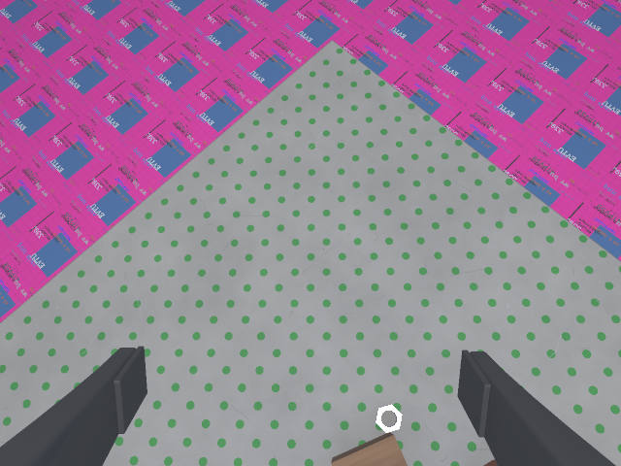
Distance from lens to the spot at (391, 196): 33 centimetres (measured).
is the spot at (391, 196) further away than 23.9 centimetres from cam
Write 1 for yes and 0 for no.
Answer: 1
